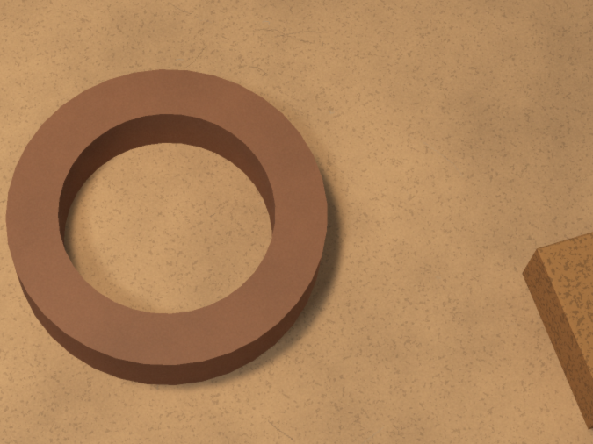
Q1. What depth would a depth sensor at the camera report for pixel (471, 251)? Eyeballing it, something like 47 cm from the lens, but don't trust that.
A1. approx. 52.3 cm

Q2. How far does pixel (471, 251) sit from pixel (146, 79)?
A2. approx. 13.4 cm

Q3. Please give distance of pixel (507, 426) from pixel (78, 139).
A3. approx. 18.1 cm

